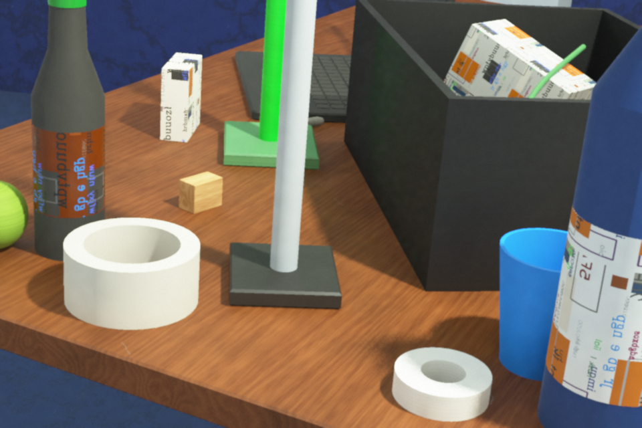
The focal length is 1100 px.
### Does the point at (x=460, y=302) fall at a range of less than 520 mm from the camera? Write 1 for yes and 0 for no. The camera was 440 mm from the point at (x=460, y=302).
1

